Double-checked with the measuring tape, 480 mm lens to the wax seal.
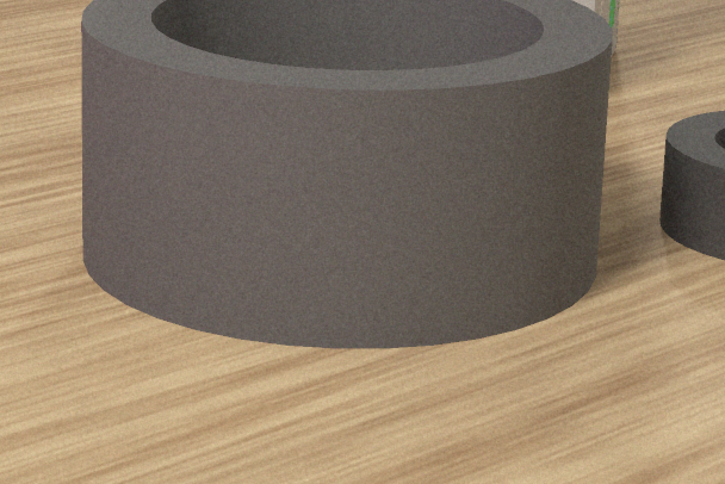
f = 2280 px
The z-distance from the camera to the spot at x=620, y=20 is 655 mm.
